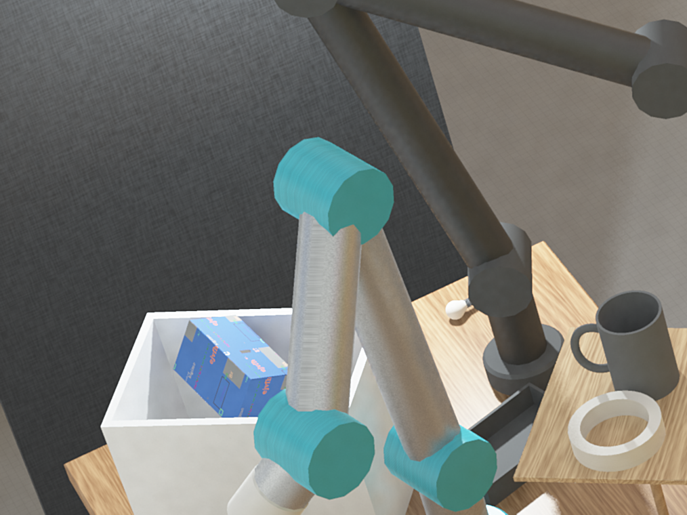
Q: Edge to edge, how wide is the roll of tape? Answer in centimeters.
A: 10
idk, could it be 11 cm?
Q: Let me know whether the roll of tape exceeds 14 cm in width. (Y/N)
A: N
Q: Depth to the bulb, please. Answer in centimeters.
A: 515
